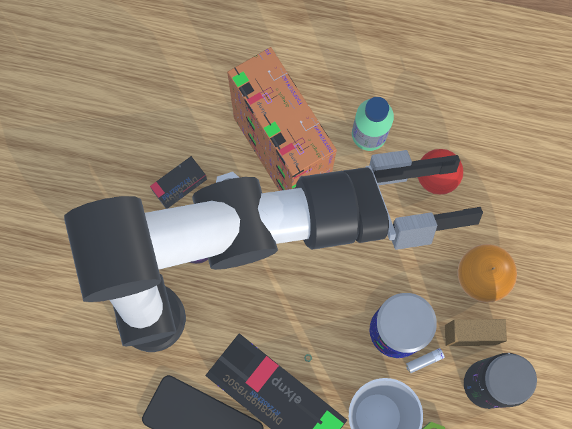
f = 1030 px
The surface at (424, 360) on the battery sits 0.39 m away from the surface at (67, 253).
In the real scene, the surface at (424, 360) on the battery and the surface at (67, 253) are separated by 0.39 m, point to point.
